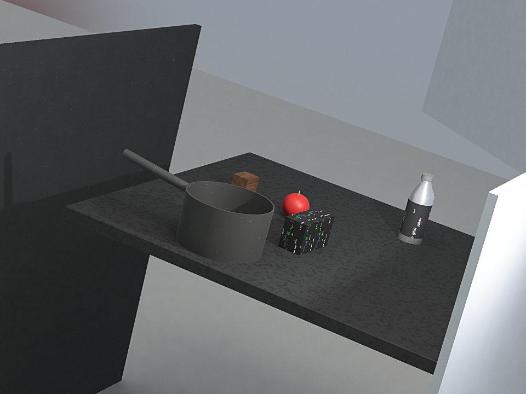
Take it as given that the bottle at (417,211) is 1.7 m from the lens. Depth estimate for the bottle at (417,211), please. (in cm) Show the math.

Distance from the camera = 170.0 cm (from the question)
So the depth is 170.0 cm.
